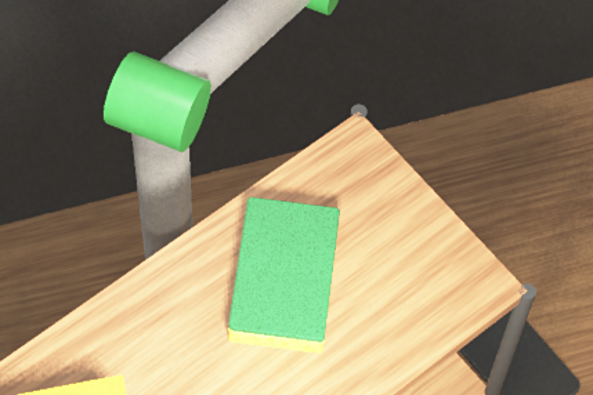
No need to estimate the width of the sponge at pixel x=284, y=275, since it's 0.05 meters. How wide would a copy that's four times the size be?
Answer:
0.2 meters
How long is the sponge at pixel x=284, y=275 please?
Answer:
0.08 meters
